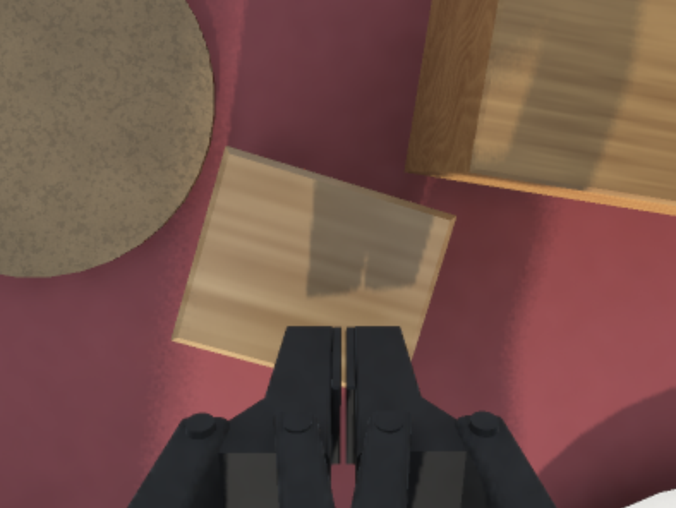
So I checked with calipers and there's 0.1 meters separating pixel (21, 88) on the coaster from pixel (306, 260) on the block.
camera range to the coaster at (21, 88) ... 0.188 meters
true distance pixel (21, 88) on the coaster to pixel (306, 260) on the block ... 0.1 meters
